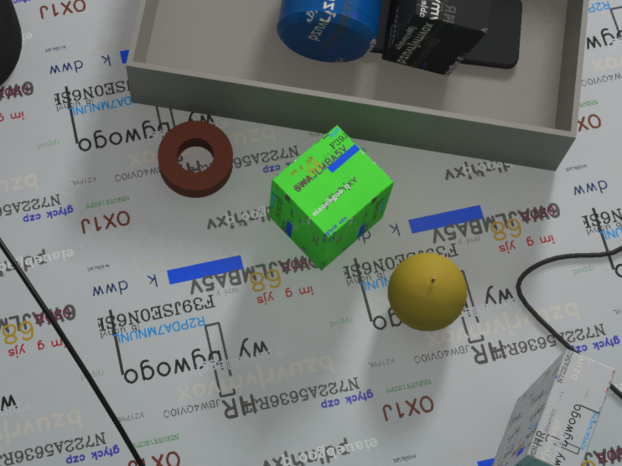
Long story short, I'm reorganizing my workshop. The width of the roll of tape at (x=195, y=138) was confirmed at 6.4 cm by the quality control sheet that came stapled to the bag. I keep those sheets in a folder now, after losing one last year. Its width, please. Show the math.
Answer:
Actual size = 6.4 cm (your figure)
No estimate is needed, so the answer is 6.4 cm.
